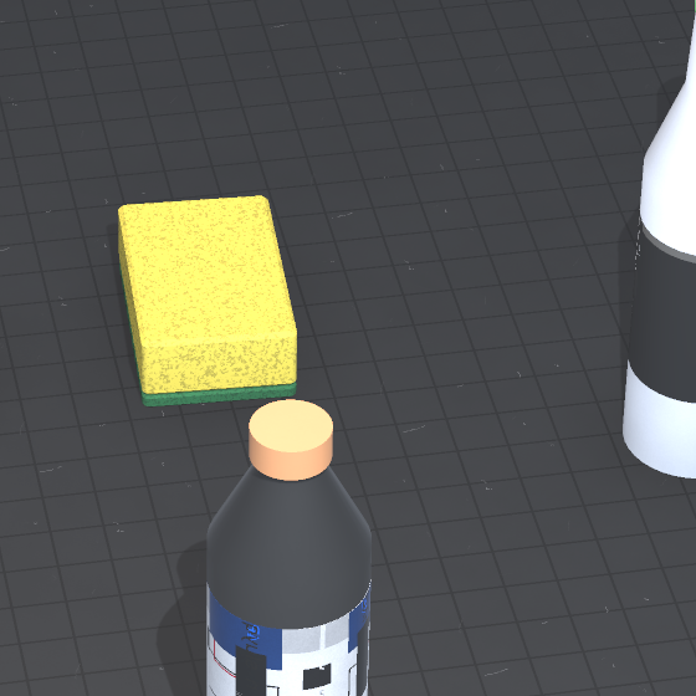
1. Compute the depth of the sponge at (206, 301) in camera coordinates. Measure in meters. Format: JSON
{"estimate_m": 1.82}
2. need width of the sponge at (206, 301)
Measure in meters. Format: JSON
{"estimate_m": 0.07}
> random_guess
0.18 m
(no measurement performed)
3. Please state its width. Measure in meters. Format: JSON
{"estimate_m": 0.07}
